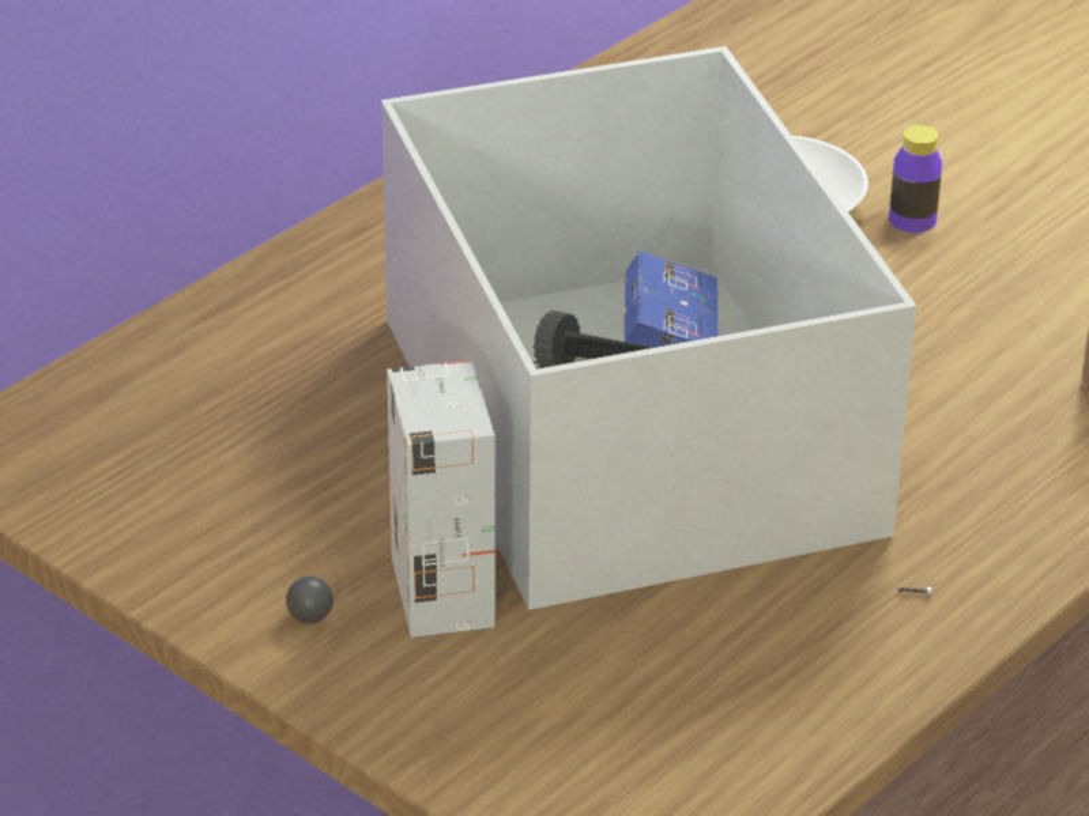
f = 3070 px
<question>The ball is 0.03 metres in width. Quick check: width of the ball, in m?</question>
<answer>0.03 metres</answer>
